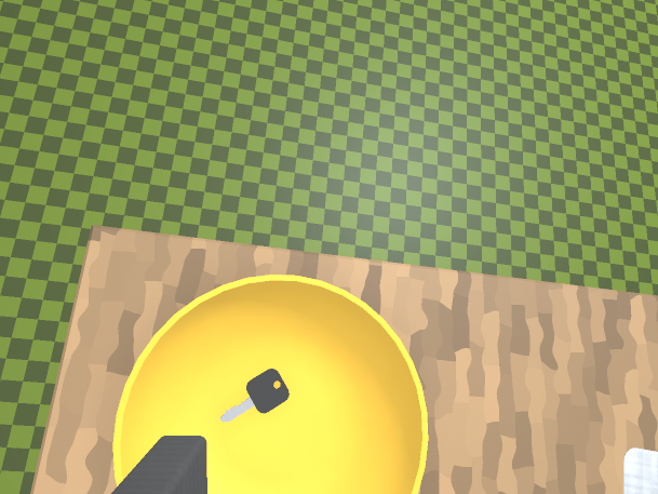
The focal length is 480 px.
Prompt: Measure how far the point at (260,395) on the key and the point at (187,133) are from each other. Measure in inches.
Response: They're about 32.9 inches apart.

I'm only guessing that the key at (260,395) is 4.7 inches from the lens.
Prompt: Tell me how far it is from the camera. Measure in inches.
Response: 10 inches or so.

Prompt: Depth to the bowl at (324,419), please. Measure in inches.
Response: Close to 10.2 inches.

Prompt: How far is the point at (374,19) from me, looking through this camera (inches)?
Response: It's roughly 45 inches from the lens.

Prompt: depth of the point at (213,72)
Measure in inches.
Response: Depth: 40.6 inches.

